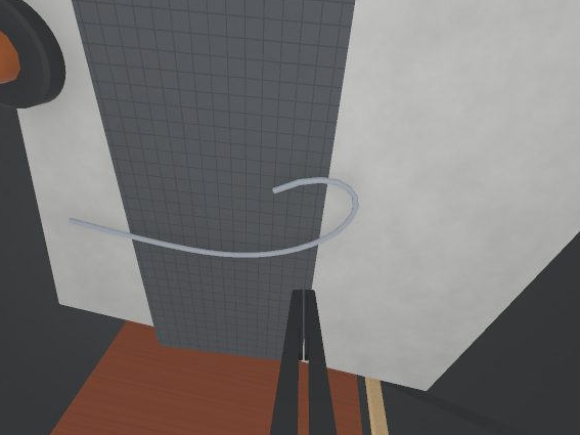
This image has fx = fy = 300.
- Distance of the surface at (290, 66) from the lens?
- 9.6 inches
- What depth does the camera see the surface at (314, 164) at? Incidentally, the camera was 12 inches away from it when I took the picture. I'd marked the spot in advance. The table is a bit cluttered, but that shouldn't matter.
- 12 inches
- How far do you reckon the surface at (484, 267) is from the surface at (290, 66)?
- 12.5 inches
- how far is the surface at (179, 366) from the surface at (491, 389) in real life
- 65.5 inches
